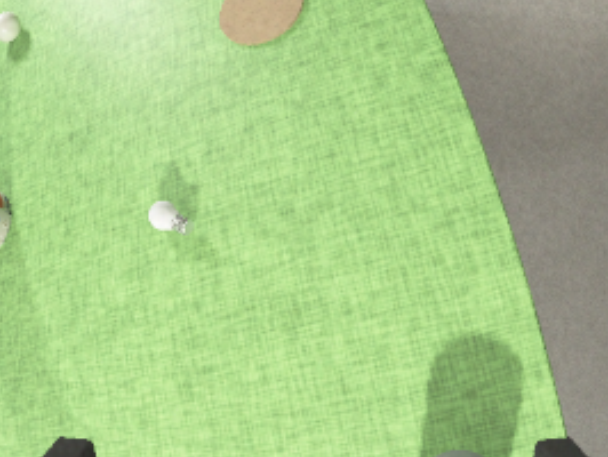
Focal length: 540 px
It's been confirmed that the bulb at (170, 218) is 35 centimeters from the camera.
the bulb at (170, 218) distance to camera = 35 centimeters
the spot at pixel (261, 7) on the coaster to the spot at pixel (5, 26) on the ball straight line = 28.9 centimeters
